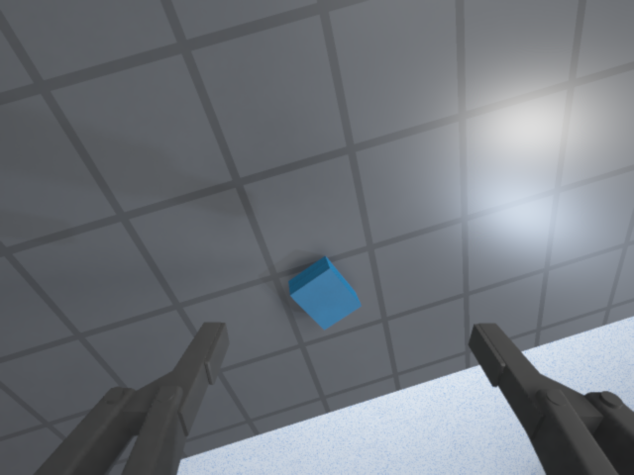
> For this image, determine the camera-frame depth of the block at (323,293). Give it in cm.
~16.9 cm
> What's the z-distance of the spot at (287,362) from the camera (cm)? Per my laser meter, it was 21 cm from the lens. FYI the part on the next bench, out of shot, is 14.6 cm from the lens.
21 cm
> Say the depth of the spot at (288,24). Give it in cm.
~12.5 cm
